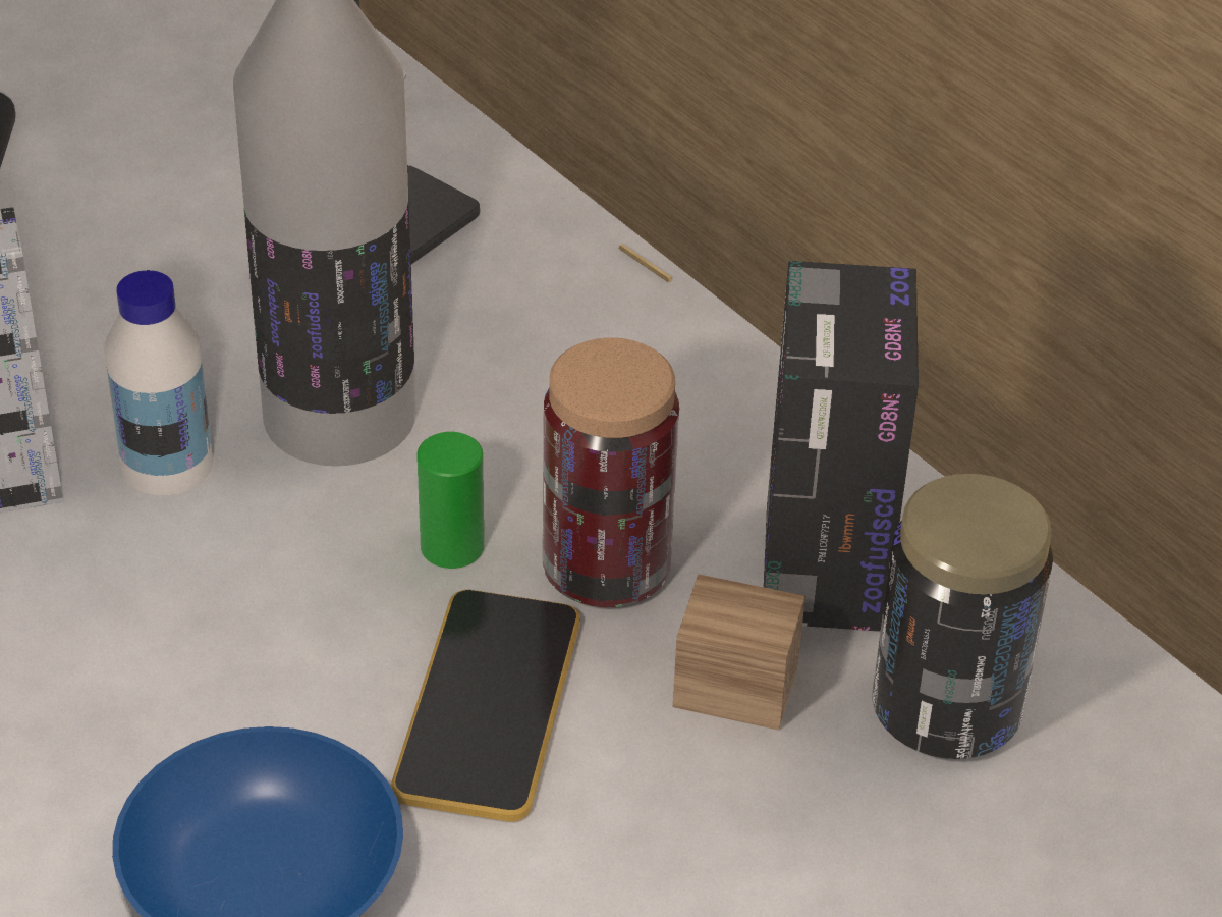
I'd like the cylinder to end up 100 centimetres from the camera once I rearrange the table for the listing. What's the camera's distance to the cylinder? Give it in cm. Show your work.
Actual size ≈ 3.4 cm
Edge pixels: (418, 501), (482, 498)
Size in the image = √((482 − 418)² + (501 − 498)²) = 64 px
Focal length ≈ 2640 px
Depth = focal length × actual size / size in the image = 2640 × 3.4 / 64 = 140.2 cm
